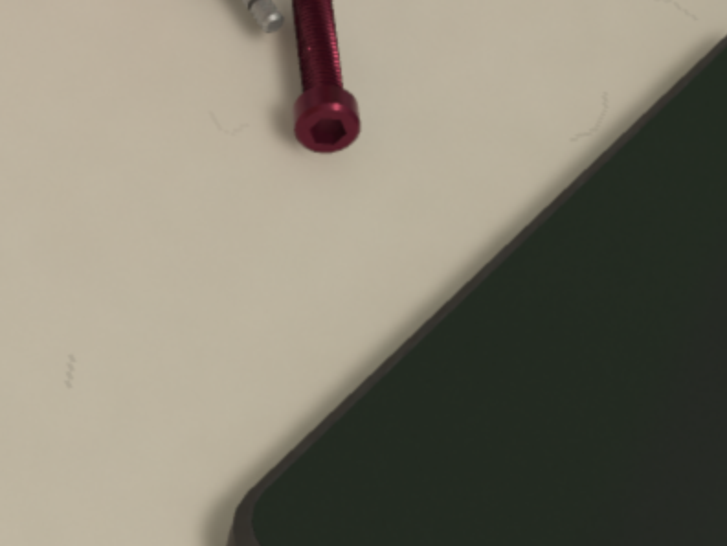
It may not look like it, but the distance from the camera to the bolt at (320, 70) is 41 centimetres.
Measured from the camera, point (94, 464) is 35.9 centimetres away.
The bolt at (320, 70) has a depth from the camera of 41 centimetres.
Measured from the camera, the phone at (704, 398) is 37.8 centimetres away.
